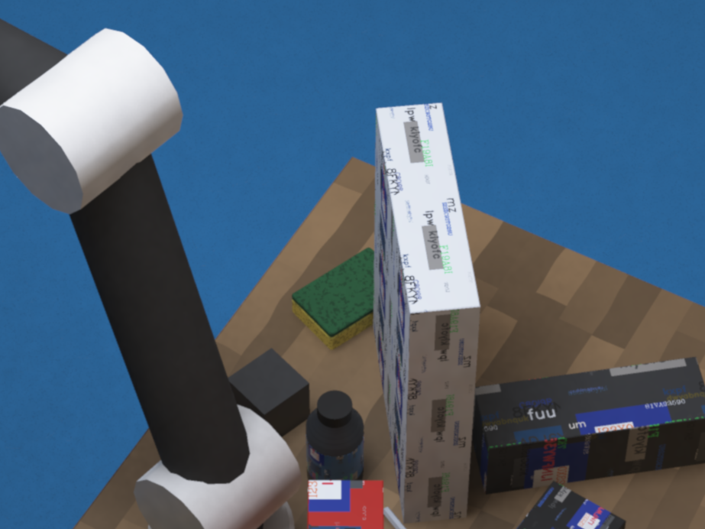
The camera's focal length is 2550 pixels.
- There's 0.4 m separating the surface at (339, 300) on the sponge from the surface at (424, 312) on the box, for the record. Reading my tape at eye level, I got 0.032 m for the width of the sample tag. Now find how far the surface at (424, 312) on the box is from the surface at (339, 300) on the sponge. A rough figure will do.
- Straight line: 0.4 m.
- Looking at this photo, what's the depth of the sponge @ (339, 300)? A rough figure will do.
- It's 2.6 m away.
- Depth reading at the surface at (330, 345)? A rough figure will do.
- 2.6 m.
